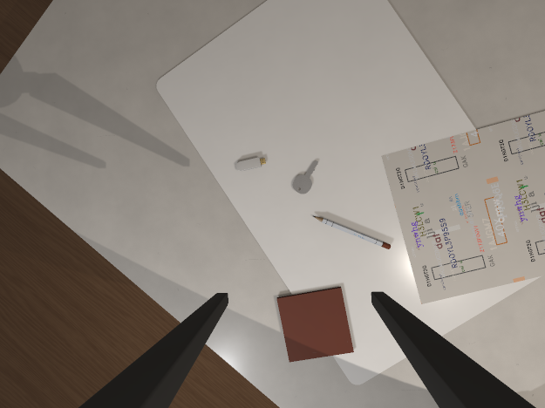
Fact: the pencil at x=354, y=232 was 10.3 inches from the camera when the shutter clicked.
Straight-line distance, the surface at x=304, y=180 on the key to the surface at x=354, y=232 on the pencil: 3.1 inches.
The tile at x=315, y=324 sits 10.7 inches from the camera.
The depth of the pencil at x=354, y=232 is 10.3 inches.
